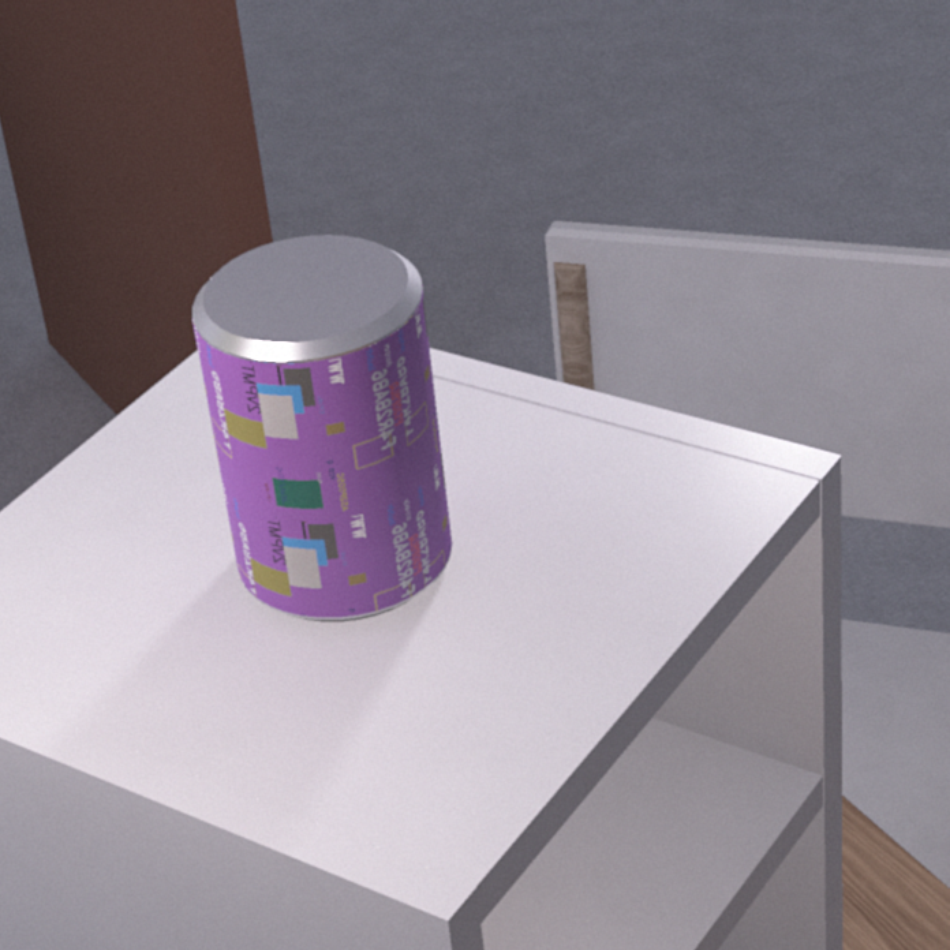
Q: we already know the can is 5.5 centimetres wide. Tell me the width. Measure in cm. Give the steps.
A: Physical span = 5.5 cm (your figure)
So the width is 5.5 cm.
